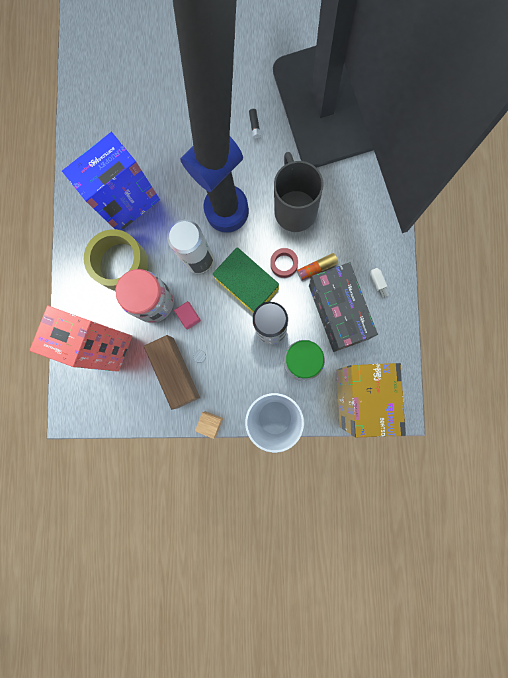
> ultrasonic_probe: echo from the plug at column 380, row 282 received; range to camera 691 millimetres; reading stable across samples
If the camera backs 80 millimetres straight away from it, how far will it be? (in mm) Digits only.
771
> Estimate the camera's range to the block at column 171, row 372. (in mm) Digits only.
659
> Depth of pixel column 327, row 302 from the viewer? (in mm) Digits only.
634
